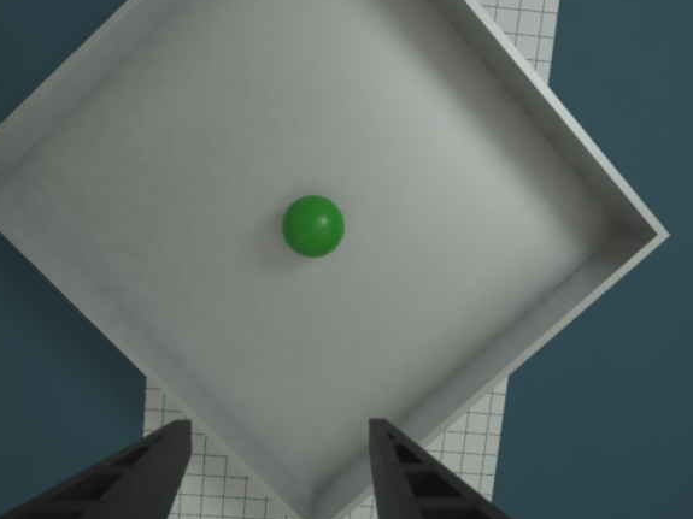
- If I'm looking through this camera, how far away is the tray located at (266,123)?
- roughly 35.8 cm
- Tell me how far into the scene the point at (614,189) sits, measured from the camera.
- roughly 34.4 cm
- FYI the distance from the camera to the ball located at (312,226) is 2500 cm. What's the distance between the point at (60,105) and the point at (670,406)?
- roughly 45.9 cm
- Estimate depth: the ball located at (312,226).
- About 32.9 cm, going by the photo. Is 2500 cm a typo?
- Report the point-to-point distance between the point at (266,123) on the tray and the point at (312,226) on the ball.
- roughly 8.1 cm
